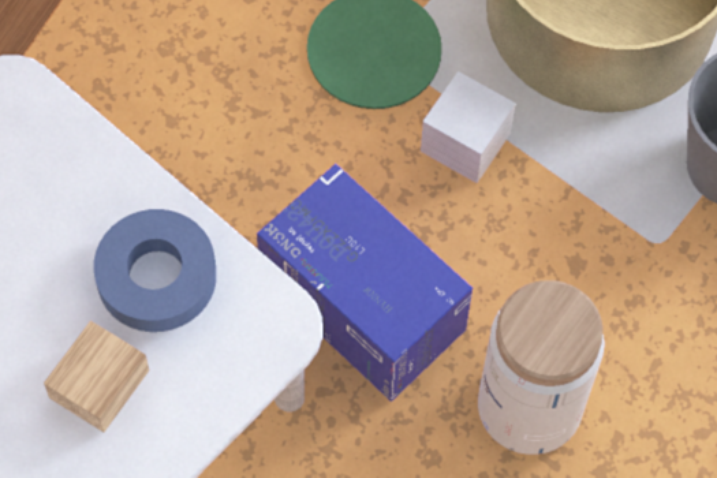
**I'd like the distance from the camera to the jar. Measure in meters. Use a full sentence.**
The jar sits 1.185 m from the camera.

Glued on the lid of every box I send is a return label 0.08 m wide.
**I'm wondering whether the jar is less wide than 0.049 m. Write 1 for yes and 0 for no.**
0

